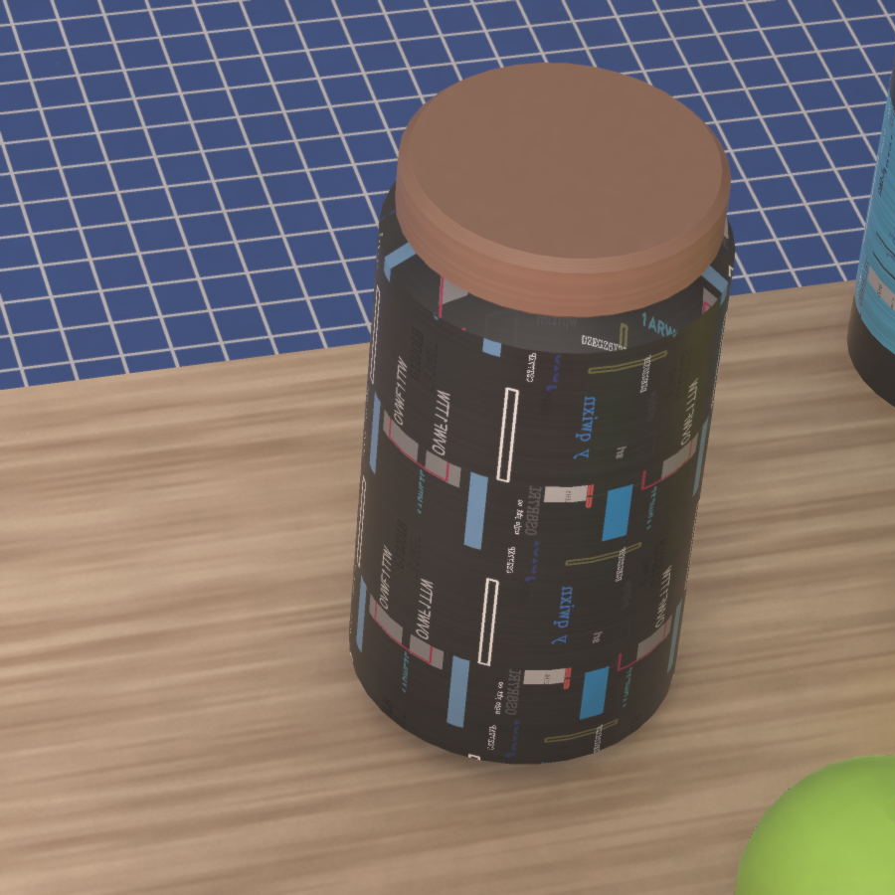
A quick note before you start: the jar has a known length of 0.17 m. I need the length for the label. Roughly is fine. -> 0.17 m
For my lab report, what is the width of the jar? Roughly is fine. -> About 0.08 m
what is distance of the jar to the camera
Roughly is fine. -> About 0.94 m
